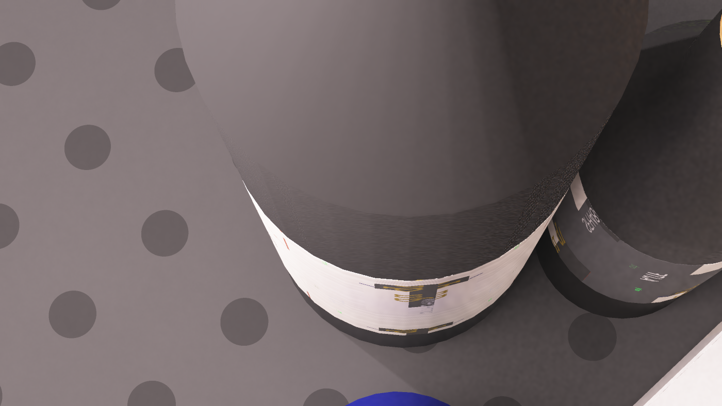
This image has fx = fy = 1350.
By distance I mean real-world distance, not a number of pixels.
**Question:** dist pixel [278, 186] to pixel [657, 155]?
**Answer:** approx. 4.1 inches

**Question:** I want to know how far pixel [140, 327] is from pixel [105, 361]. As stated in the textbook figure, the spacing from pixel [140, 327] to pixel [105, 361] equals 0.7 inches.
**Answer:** 0.7 inches

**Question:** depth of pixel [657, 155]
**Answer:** approx. 13.2 inches

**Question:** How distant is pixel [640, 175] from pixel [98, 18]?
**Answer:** approx. 10.3 inches

